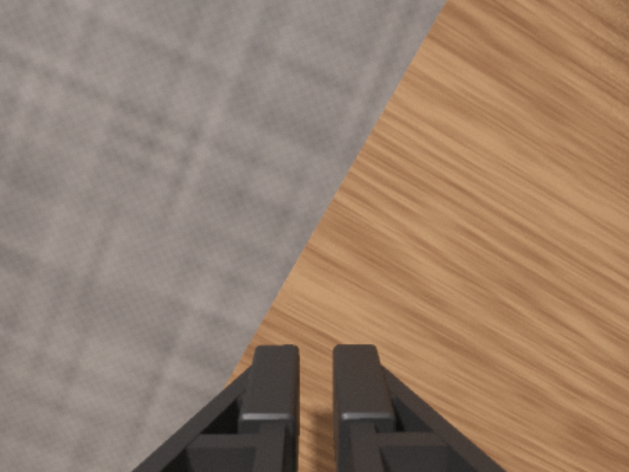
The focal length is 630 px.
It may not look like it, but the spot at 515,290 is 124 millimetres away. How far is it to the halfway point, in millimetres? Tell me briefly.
That comes to 62 millimetres.
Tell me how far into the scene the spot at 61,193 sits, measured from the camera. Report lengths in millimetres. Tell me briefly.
In camera coordinates, the spot at 61,193 has a depth of 121 millimetres.
